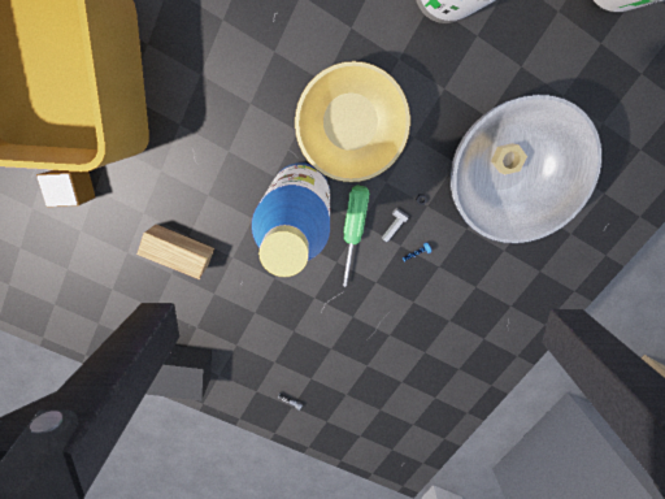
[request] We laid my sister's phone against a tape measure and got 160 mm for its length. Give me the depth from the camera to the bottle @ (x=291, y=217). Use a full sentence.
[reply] The depth at the bottle @ (x=291, y=217) is 263 mm.
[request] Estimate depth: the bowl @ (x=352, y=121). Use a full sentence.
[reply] The camera sees the bowl @ (x=352, y=121) at a depth of 377 mm.
